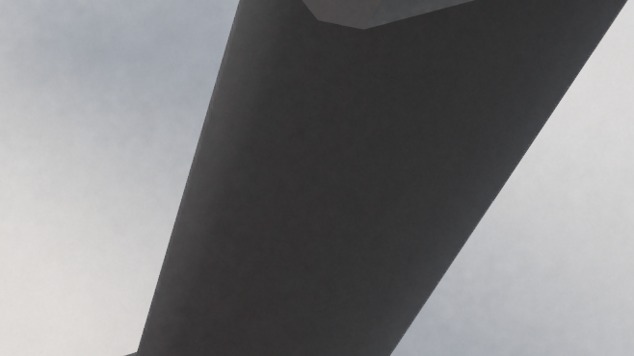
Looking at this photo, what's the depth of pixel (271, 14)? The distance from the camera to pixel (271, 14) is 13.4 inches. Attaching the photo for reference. 13.4 inches
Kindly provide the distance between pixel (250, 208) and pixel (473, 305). 17.7 inches
